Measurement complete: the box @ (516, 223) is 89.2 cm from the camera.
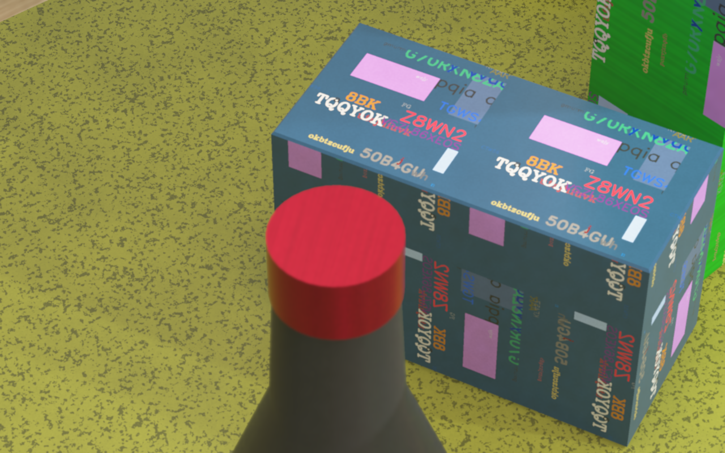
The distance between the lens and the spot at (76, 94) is 110.3 cm.
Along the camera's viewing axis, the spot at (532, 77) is 111 cm out.
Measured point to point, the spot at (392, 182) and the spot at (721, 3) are 14.9 cm apart.
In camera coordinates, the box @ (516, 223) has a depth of 89.2 cm.
